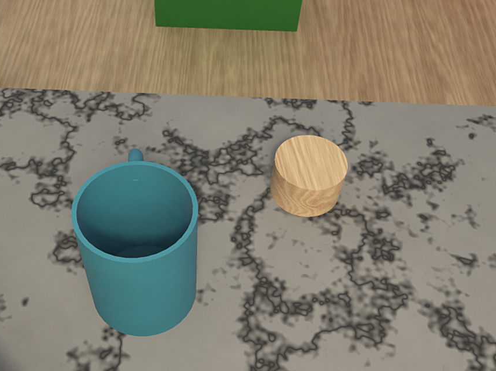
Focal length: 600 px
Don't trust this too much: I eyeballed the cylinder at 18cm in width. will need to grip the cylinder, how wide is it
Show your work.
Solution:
Depth ~ 45.6 cm
Endpoints: (273, 164), (341, 187)
Apparent size = sqrt((341 - 273)**2 + (187 - 164)**2) = 72 px
Actual size = depth * apparent size / focal length = 45.6 * 72 / 600 = 5.5 cm
